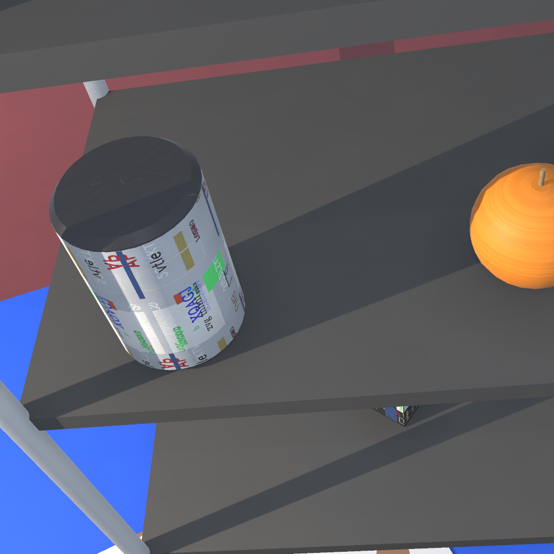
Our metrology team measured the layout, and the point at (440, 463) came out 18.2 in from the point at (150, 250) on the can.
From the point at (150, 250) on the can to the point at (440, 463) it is 18.2 in.
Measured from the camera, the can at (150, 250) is 17.4 in away.
